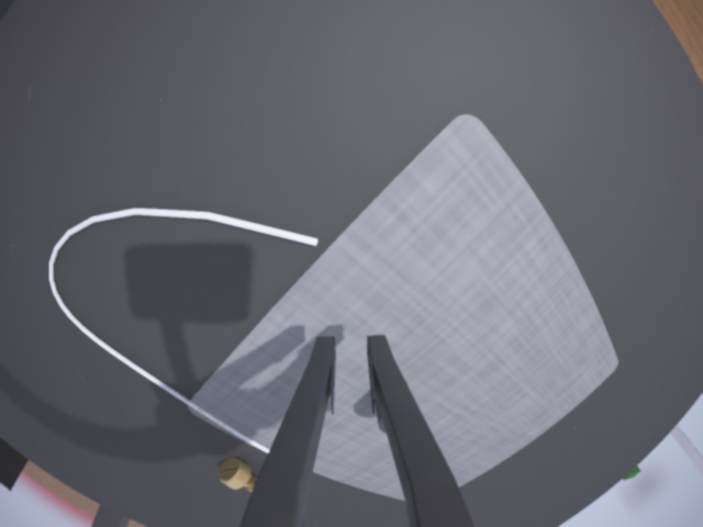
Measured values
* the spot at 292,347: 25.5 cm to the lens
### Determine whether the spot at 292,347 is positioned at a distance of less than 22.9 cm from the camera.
no

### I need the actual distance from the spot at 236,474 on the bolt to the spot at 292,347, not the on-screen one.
20.5 cm

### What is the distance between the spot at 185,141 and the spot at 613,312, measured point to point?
46 cm

